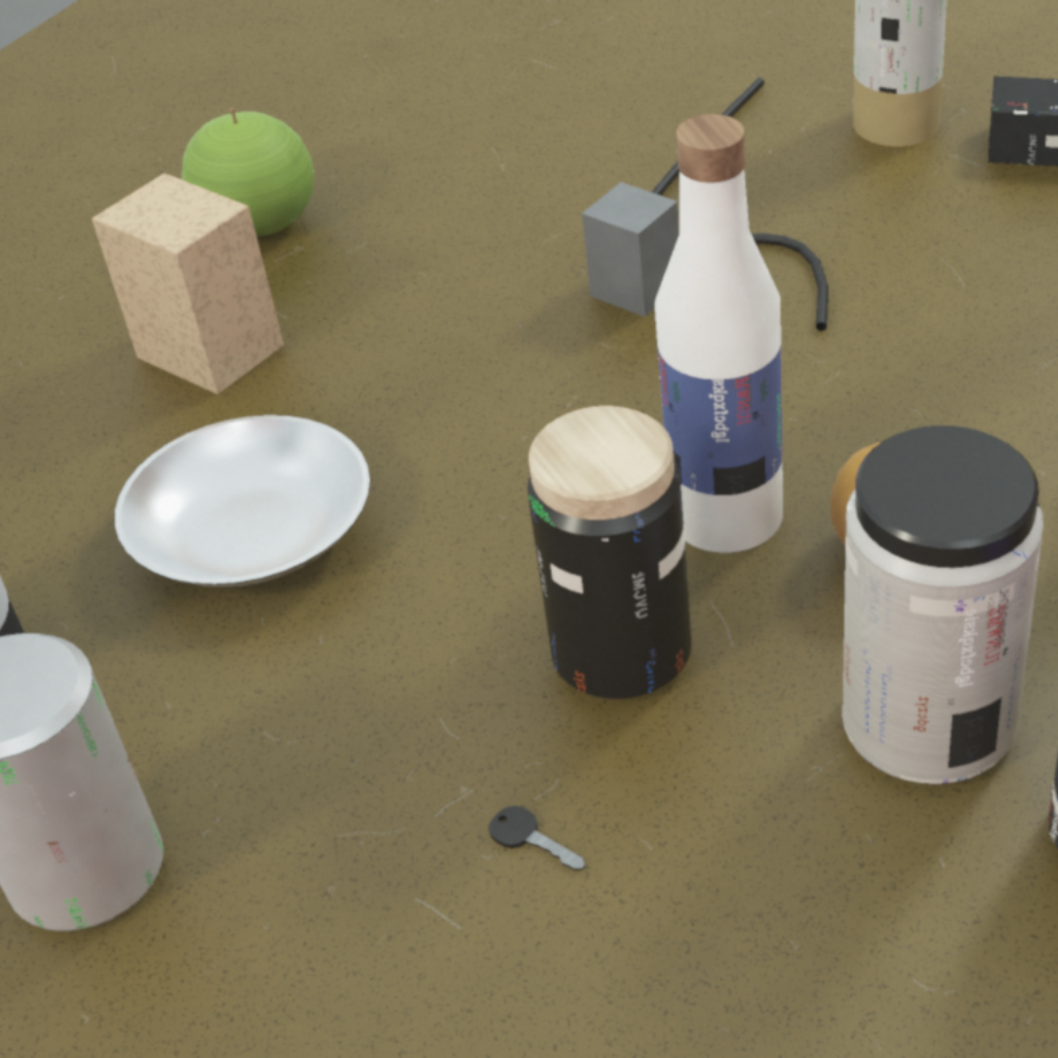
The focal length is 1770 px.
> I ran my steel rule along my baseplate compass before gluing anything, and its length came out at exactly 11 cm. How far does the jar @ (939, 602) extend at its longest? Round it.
16 cm
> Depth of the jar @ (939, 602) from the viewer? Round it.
72 cm
